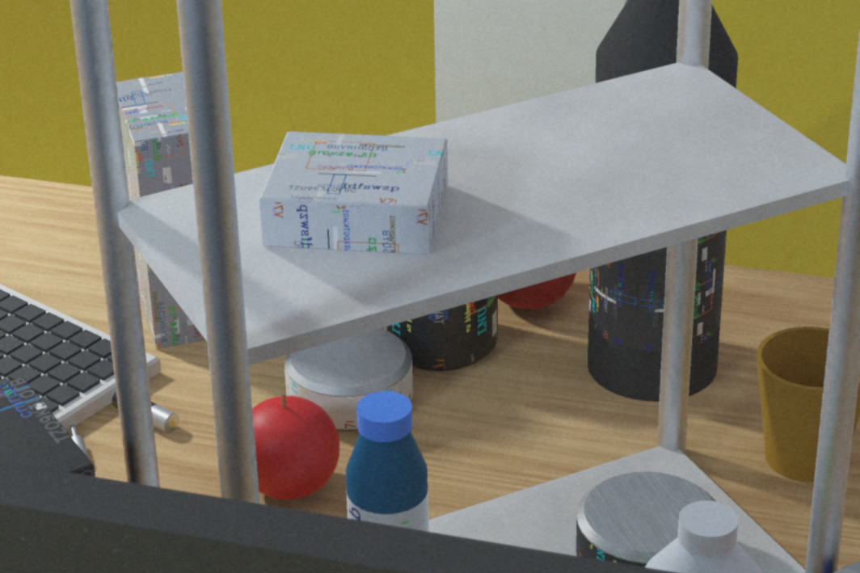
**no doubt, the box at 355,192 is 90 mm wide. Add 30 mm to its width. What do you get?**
Going by the figure you gave, it's 120 mm.

